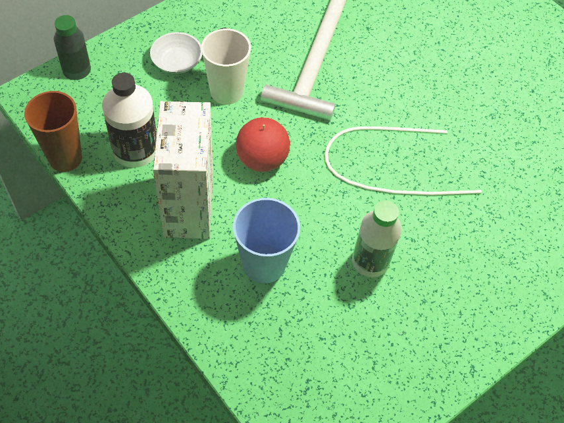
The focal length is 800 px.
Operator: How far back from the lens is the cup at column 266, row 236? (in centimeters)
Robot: approx. 107.2 cm
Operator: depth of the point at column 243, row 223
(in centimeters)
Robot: approx. 102.5 cm
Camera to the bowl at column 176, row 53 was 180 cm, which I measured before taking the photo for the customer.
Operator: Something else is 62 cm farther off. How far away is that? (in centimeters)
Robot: 242 cm
